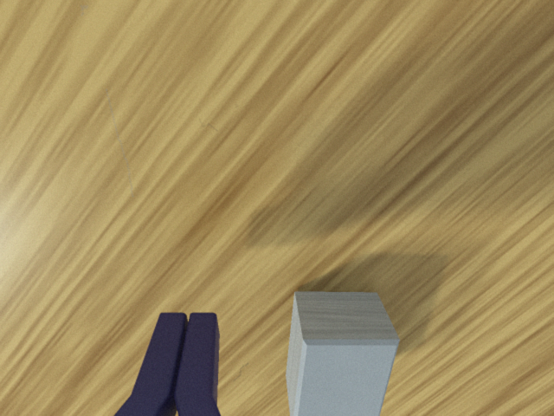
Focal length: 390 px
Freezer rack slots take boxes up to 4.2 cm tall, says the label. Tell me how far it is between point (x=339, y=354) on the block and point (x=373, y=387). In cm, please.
Around 2.3 centimetres
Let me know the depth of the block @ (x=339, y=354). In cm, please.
Around 13.7 centimetres
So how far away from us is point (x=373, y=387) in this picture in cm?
Around 14.6 centimetres
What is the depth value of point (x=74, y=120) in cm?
Around 12.6 centimetres
